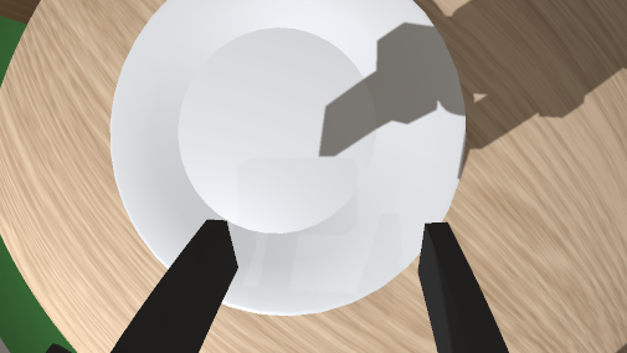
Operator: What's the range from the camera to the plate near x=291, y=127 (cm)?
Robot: 16 centimeters.
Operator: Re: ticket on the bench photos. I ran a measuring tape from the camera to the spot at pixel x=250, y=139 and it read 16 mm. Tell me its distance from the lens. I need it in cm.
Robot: Roughly 16 centimeters. The 16 mm figure must have the wrong number or unit.
